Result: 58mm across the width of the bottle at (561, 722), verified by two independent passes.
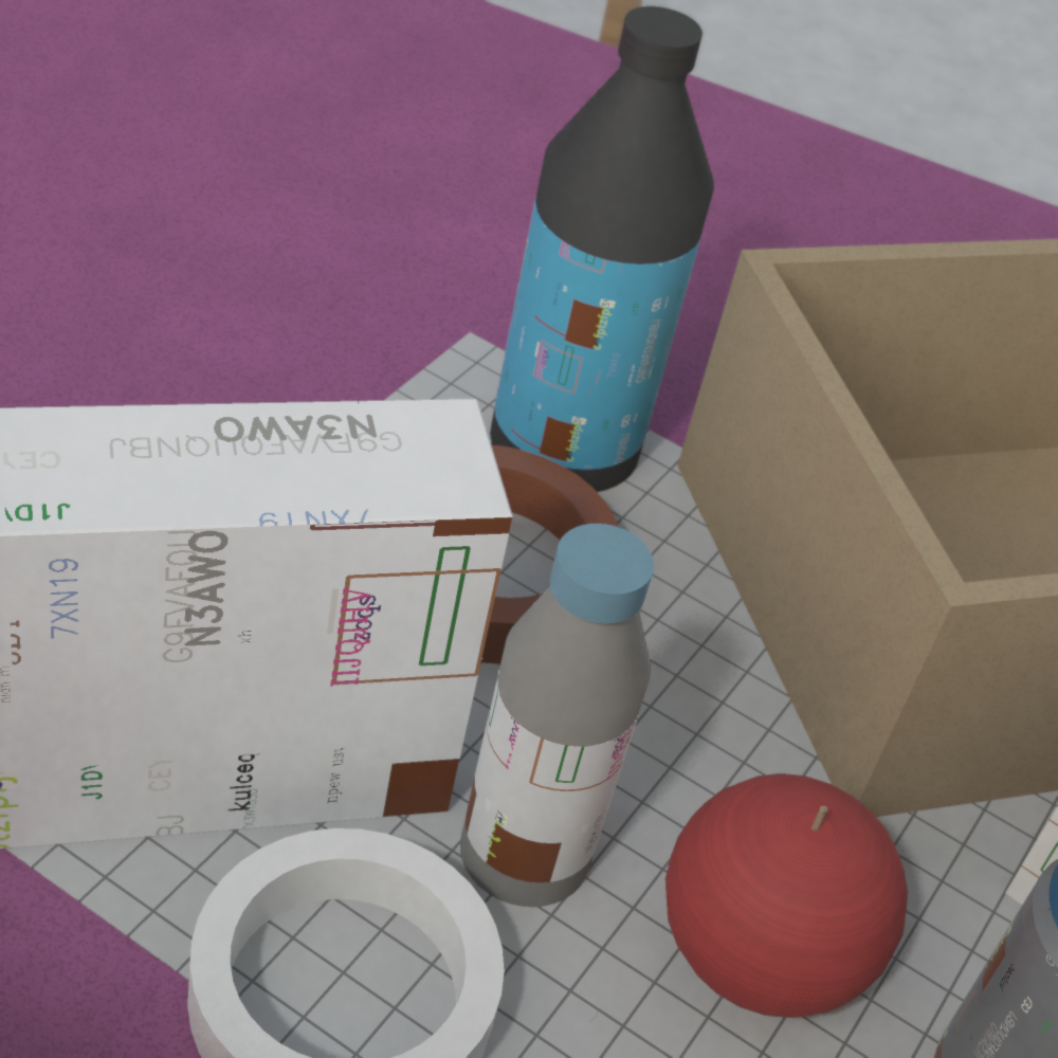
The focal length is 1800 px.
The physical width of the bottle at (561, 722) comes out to 58mm.
